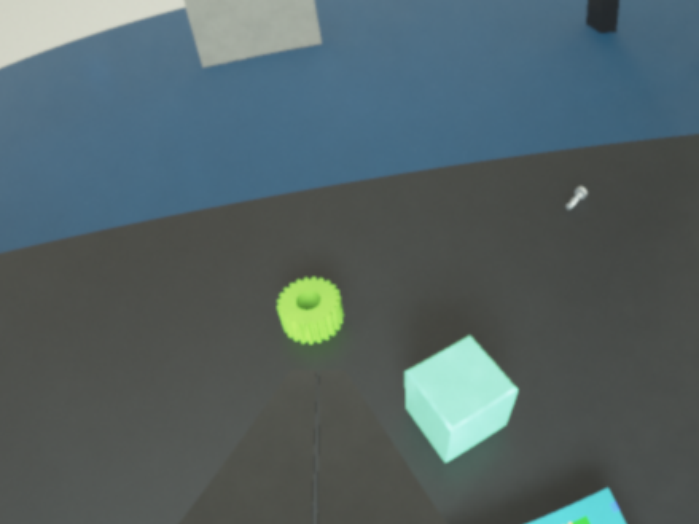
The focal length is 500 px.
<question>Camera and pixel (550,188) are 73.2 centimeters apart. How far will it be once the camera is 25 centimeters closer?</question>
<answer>Going by the figure you gave, it's 48.2 centimeters.</answer>
